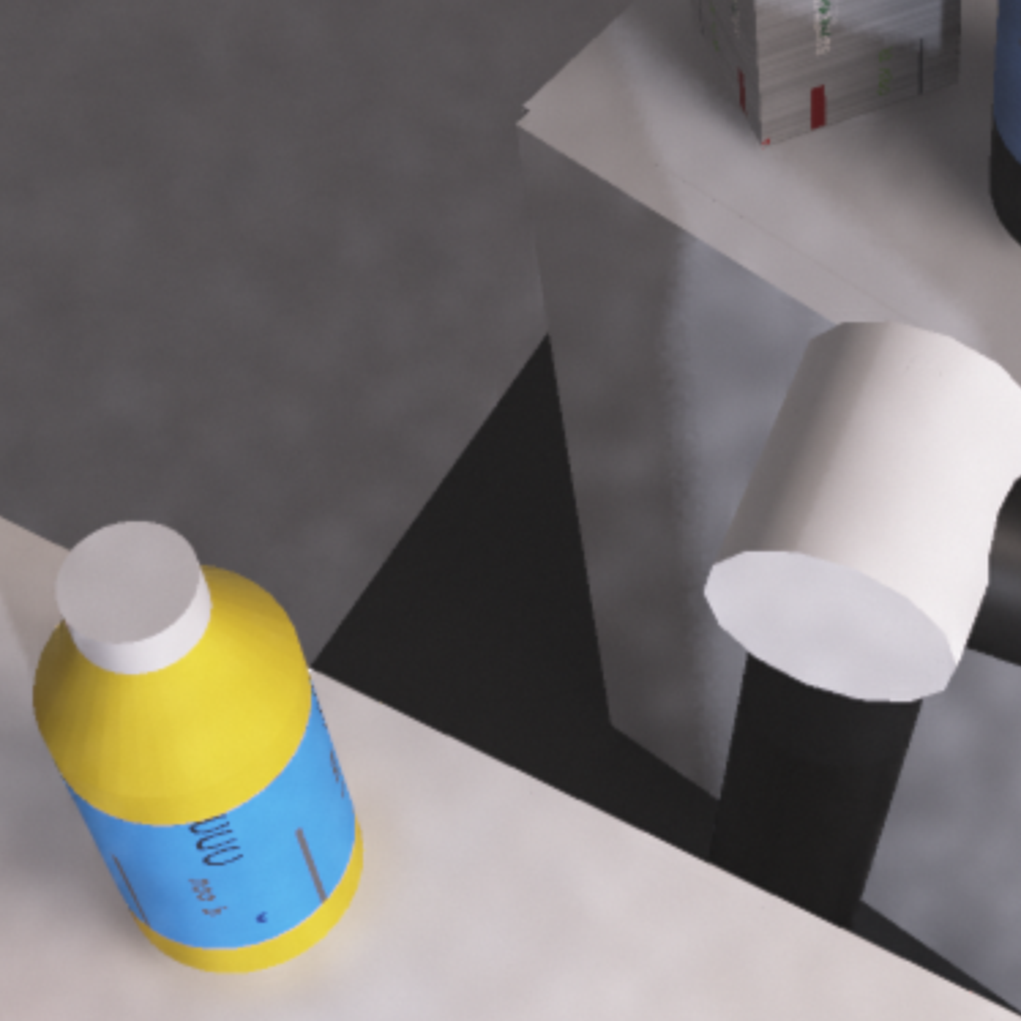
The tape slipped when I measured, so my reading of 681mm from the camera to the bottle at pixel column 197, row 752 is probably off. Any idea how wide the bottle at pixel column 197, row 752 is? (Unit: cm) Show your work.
Depth ≈ 66.3 cm
Edge pixels: (76, 804), (313, 686)
Apparent size = √((313 - 76)² + (804 - 686)²) = 265 px
Focal length ≈ 2990 px
True size = depth · apparent size / focal length = 66.3 · 265 / 2990 = 5.9 cm
